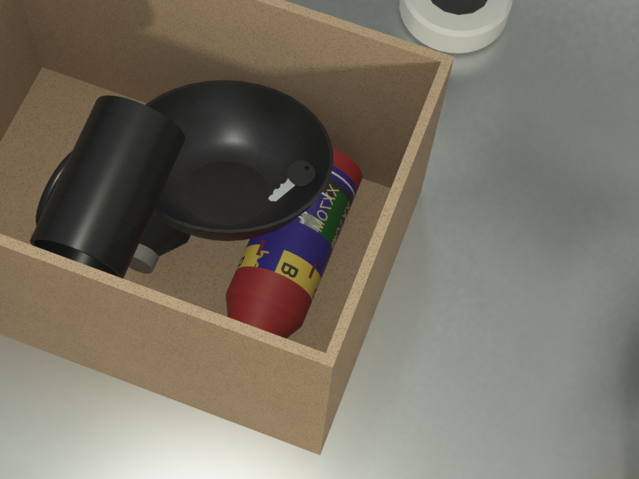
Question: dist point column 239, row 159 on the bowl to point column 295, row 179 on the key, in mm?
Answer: approx. 70 mm

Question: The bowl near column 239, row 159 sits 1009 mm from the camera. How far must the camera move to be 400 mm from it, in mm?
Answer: 609 mm

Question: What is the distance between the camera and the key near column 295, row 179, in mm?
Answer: approx. 961 mm

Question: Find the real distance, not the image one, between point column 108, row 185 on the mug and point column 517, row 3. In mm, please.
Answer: approx. 527 mm

